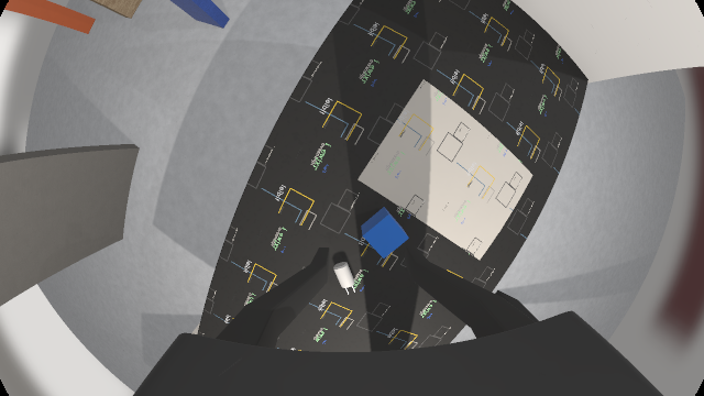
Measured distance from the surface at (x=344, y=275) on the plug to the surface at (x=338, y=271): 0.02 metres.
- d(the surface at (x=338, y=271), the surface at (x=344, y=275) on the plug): 0.02 metres
